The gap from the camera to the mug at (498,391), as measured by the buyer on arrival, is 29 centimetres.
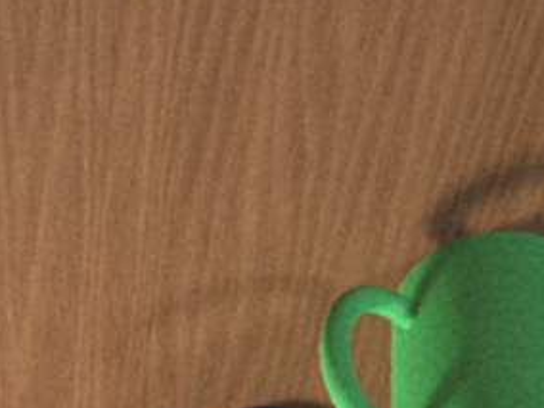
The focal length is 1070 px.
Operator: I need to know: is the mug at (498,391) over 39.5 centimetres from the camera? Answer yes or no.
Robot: No.
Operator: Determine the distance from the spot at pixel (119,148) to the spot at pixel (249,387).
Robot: 10.9 centimetres.
